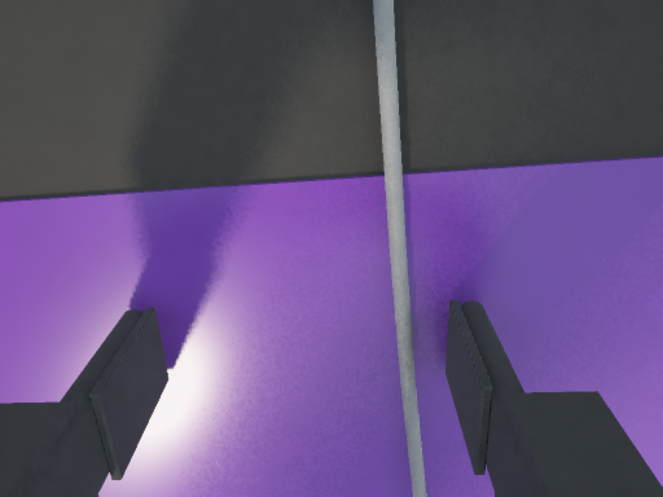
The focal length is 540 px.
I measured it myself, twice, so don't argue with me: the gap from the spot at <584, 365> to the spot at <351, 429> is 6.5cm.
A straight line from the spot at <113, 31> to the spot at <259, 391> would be 9.5cm long.
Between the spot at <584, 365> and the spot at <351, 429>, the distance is 6.5cm.
